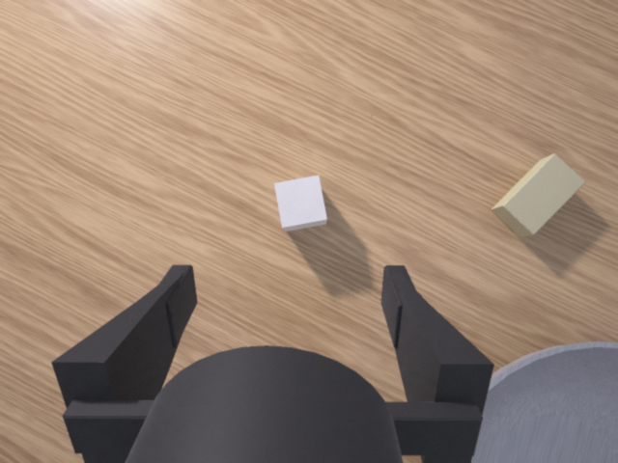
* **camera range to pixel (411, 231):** 27.2 cm
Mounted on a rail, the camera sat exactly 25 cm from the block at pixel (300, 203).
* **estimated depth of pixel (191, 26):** 29.3 cm
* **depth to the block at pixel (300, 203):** 25 cm
